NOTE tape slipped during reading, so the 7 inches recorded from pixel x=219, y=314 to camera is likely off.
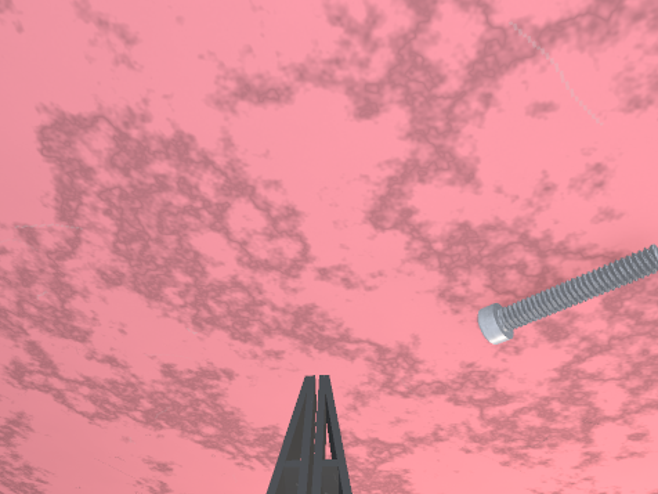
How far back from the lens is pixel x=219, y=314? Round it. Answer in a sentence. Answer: It's roughly 8 inches from the lens.
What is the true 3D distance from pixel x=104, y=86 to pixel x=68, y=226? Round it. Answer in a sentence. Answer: They're about 2 inches apart.
